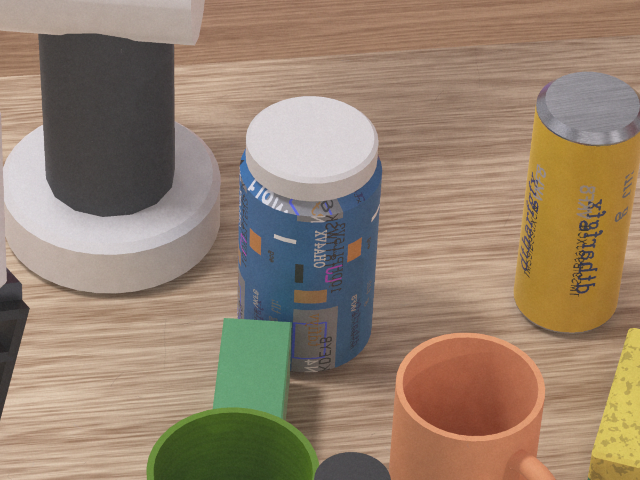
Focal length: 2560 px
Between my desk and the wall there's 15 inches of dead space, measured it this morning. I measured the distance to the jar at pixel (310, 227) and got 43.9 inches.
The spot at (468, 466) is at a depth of 41.1 inches.
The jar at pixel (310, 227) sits 43.9 inches from the camera.
